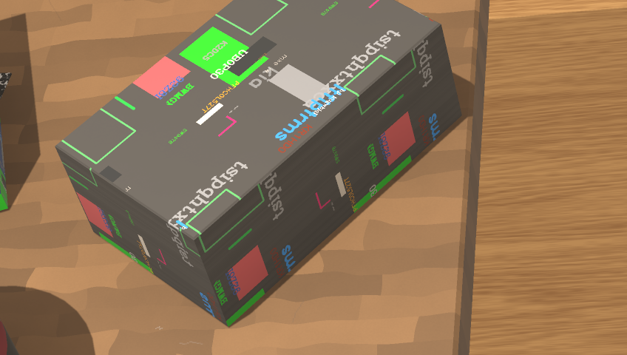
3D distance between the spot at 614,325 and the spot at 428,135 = 865 mm
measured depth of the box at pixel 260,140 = 836 mm
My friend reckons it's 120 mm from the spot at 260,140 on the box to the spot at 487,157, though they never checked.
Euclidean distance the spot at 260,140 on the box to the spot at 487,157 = 1067 mm
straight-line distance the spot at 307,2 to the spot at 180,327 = 160 mm
